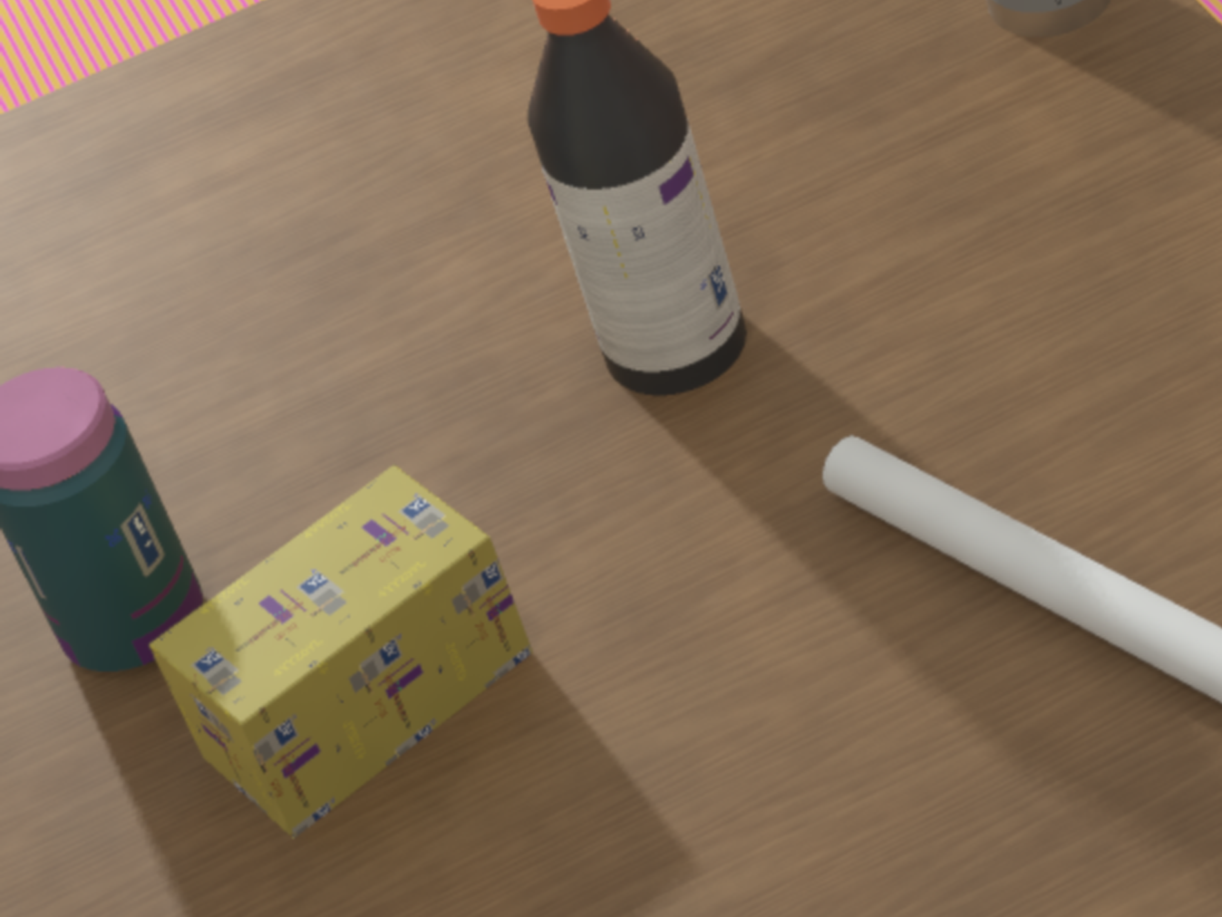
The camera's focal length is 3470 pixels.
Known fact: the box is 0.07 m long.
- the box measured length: 0.07 m
